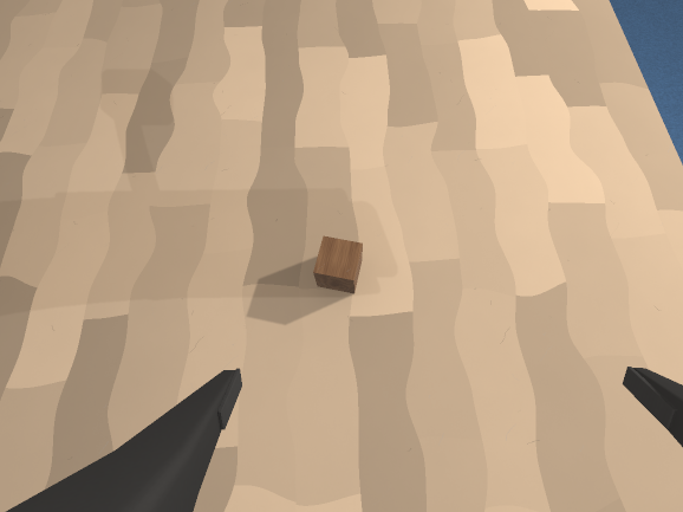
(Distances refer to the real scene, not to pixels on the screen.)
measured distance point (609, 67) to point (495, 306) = 20.8 centimetres
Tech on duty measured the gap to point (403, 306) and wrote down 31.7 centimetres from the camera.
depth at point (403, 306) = 31.7 centimetres
